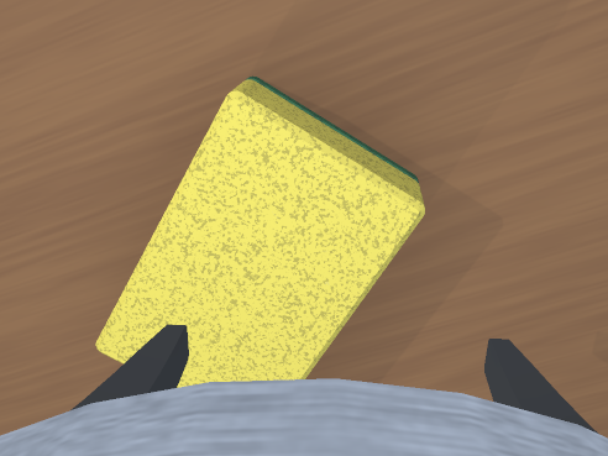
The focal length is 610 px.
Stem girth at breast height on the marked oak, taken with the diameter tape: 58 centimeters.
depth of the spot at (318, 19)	19.3 centimeters.
